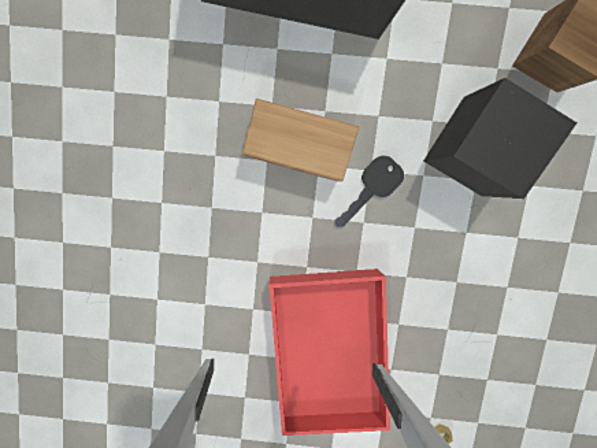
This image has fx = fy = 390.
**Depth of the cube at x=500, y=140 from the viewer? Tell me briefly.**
Depth: 22.9cm.

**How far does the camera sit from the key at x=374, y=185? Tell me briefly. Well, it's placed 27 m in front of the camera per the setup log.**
It looks closer to 27.2cm, so I'd double-check that 27 m.

